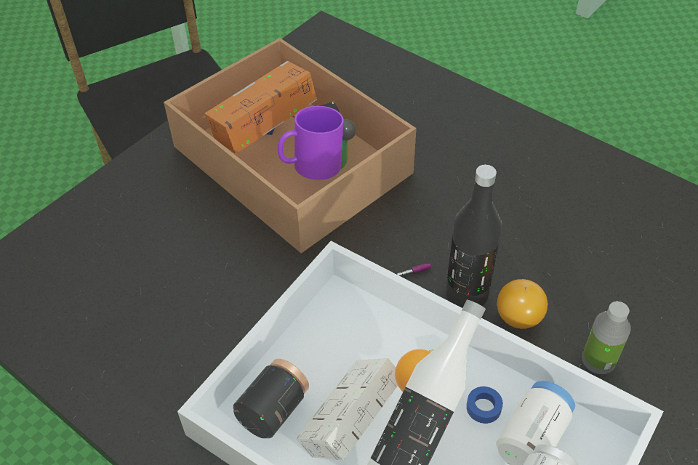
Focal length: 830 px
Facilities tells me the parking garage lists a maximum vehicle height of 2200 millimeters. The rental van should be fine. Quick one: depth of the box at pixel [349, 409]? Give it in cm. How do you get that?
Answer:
Physical size ≈ 18.5 cm
Edges: (313, 457), (389, 359)
Size in pixels = sqrt((389 - 313)^2 + (457 - 359)^2) = 124 px
Depth = focal length * physical size / size in pixels = 830 * 18.5 / 124 = 123.8 cm
